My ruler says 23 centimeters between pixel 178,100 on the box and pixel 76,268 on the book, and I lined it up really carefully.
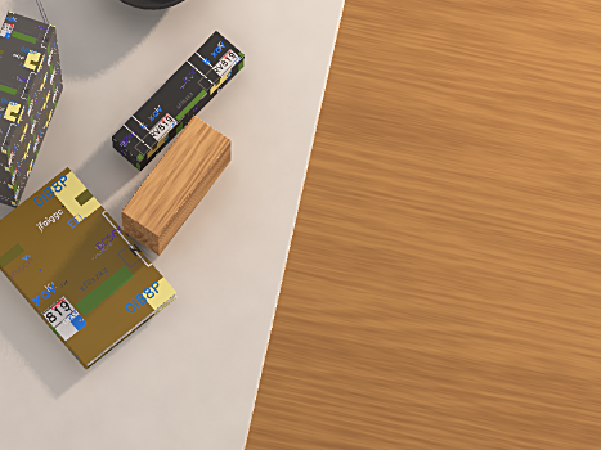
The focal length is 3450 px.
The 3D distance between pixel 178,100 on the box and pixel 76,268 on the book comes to 23 centimeters.
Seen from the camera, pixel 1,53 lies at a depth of 386 centimeters.
